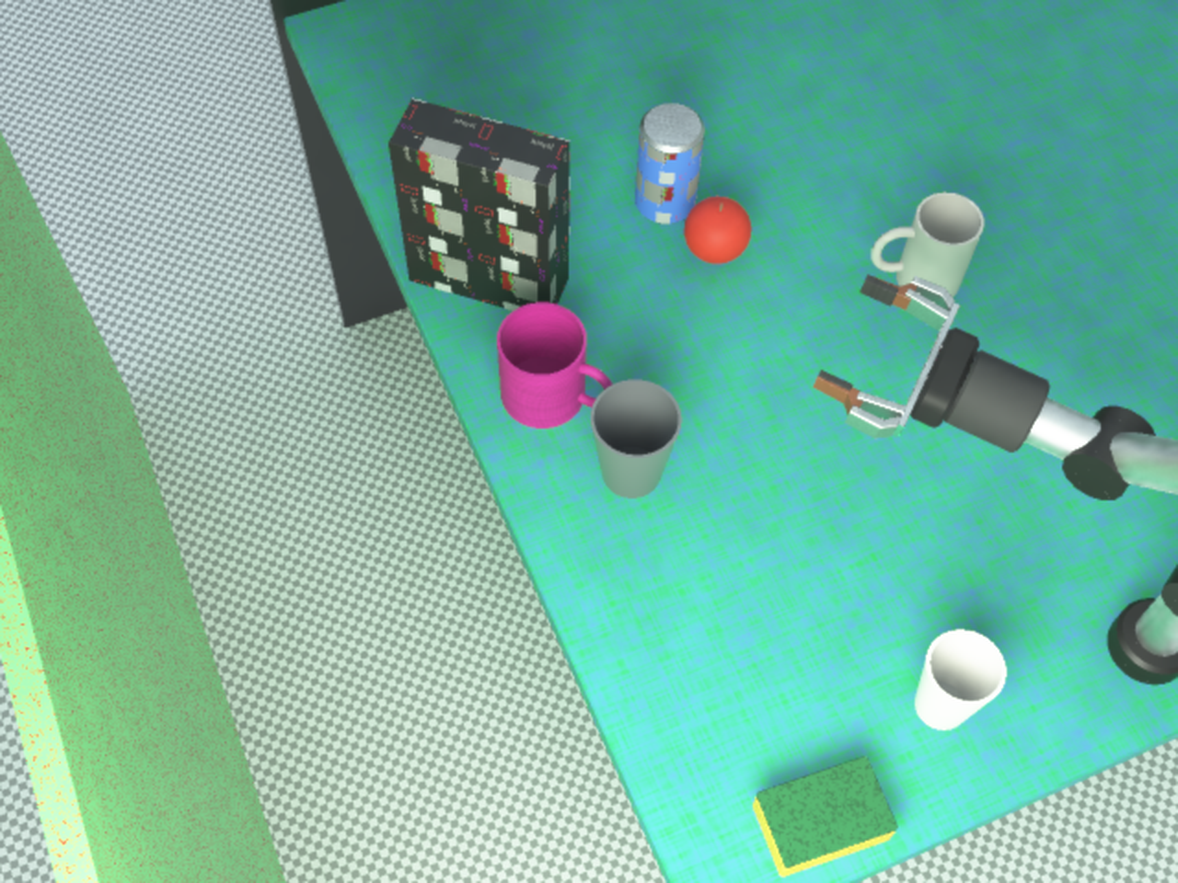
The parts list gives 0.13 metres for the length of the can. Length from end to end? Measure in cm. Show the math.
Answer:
Real size = 13.0 cm (from the question)
Answer: 13.0 cm
